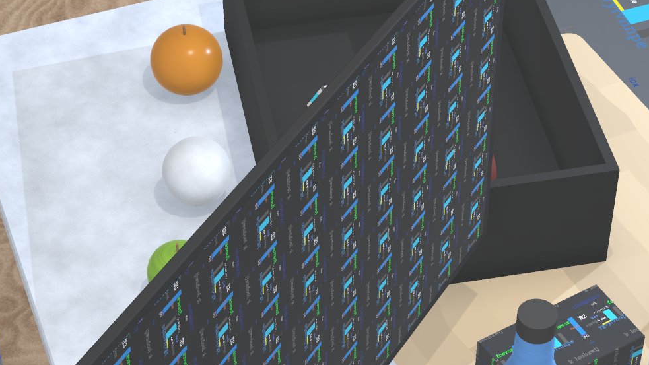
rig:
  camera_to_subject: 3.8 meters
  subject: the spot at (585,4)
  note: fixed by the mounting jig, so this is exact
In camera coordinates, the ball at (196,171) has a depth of 1.9 meters.
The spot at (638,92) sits 3.6 meters from the camera.
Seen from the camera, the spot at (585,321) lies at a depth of 1.8 meters.
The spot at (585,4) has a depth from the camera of 3.8 meters.
